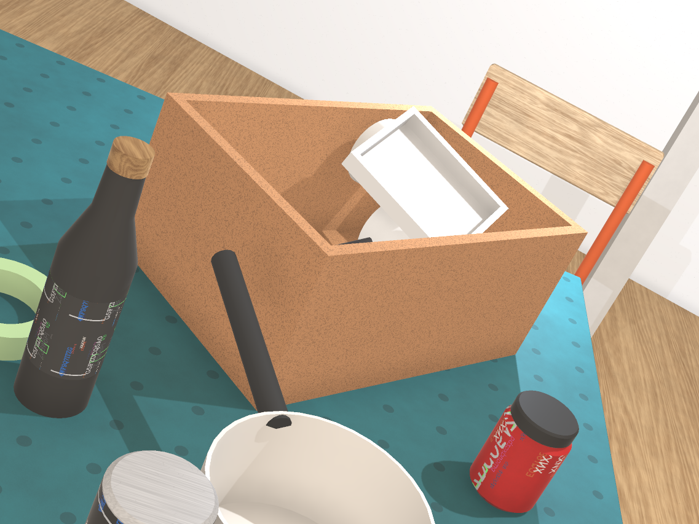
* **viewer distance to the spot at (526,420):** 35.8 inches
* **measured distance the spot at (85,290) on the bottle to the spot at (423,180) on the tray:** 17.8 inches
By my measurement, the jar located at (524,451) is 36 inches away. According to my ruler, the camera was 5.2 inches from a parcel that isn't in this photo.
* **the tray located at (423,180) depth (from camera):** 43.9 inches
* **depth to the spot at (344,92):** 158.2 inches
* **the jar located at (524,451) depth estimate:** 36 inches
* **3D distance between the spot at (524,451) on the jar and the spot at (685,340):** 113.8 inches
